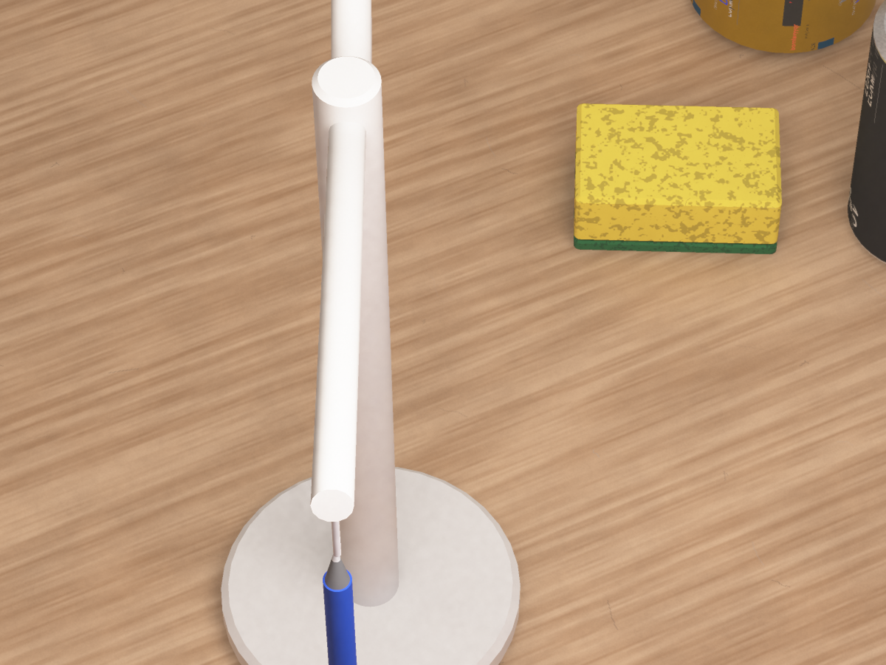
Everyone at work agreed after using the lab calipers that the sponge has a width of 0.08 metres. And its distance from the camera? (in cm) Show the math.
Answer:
Physical size ≈ 8.0 cm, as given
Edge pixels: (575, 176), (780, 181)
Size in the image = √((780 − 575)² + (181 − 176)²) = 205 px
Focal length ≈ 3190 px
Distance = focal length × physical size ÷ size in the image = 3190 × 8.0 ÷ 205 = 124.5 cm
